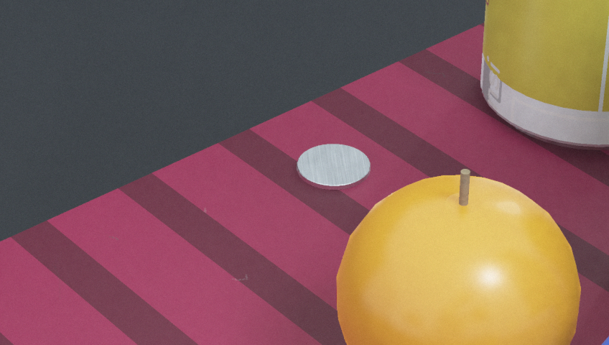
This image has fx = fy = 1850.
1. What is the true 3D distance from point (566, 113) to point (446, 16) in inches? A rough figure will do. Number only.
19
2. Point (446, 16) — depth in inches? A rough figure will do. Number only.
43
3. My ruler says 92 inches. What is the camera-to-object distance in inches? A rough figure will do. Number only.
92
